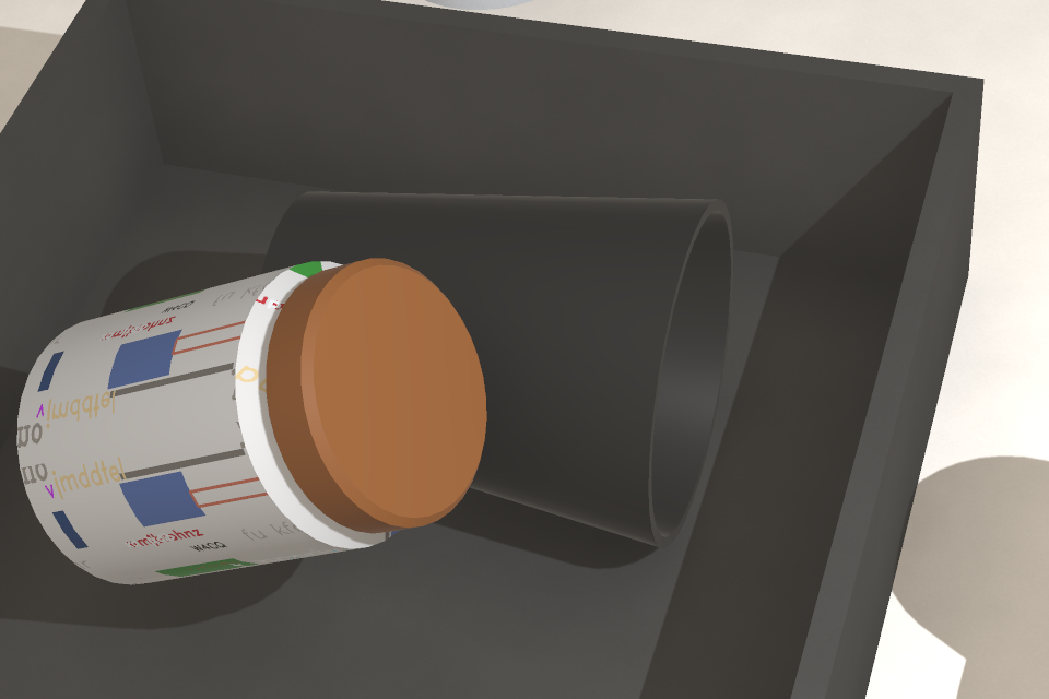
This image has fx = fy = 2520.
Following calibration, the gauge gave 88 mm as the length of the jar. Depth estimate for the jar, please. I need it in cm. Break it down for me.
Actual size ≈ 8.8 cm (from the question)
Edge pixels: (24, 482), (480, 369)
Size in pixels = √((480 - 24)² + (482 - 369)²) = 470 px
Distance from the camera = focal length × actual size / size in pixels = 2520 × 8.8 / 470 = 47.2 cm
